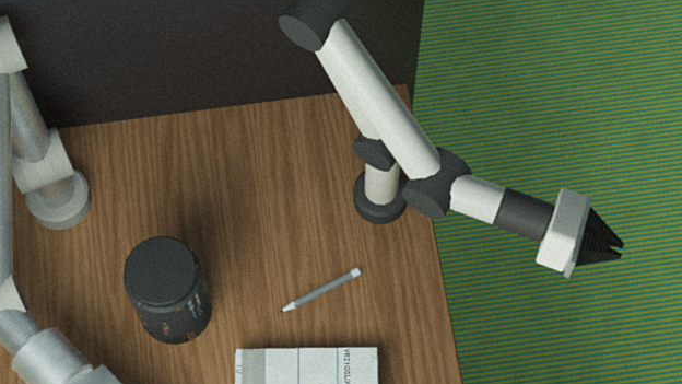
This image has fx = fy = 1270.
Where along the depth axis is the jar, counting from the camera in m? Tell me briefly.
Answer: It's 1.42 meters away.
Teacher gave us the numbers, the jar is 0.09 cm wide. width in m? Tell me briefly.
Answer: It looks closer to 0.09 meters, so I'd double-check that 0.09 cm.
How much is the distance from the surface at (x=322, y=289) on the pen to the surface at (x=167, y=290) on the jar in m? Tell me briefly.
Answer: Looks like 0.23 meters.
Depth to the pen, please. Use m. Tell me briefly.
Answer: The pen sits about 1.57 meters away.
